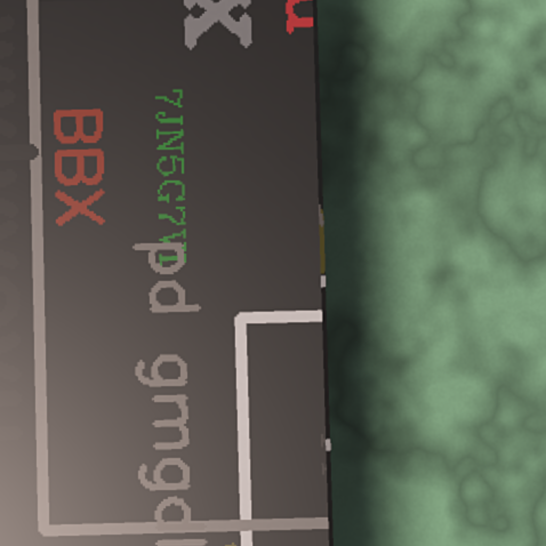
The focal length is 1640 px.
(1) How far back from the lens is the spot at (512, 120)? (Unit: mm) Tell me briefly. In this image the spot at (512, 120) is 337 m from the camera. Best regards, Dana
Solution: 337 m can't be right. It looks like about 337 millimeters.
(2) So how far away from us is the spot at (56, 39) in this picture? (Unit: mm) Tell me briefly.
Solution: Close to 261 millimeters.
